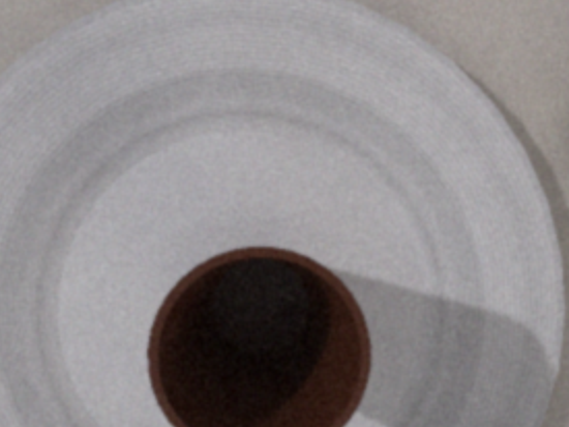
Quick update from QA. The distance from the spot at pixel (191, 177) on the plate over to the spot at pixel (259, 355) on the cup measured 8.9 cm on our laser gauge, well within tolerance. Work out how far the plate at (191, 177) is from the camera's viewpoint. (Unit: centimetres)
31.5 cm

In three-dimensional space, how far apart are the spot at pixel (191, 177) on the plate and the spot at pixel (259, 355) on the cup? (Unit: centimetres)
8.9 cm

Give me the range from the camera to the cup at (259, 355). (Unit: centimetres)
31.1 cm

